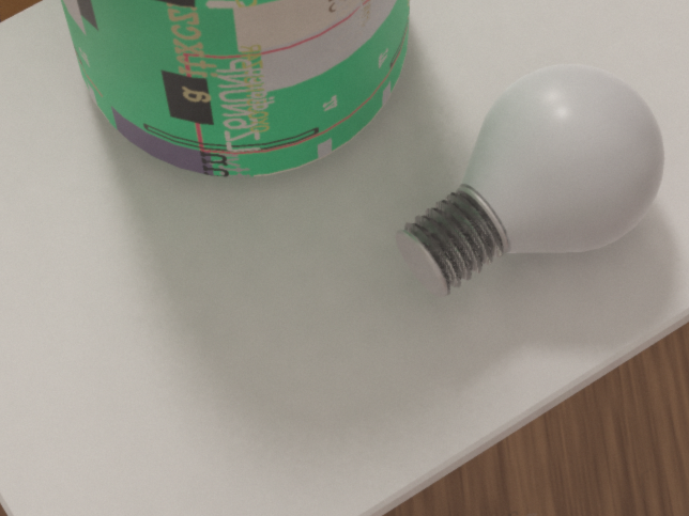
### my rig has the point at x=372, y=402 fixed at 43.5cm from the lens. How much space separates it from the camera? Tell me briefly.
Depth: 43.5cm.

